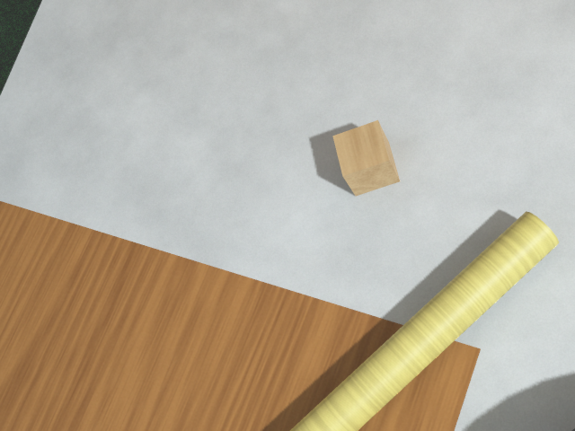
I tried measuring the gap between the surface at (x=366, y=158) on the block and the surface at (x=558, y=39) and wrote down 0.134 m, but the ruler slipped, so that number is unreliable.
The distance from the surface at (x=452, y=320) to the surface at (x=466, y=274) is 0.027 m.
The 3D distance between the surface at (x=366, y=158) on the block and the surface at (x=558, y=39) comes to 0.146 m.
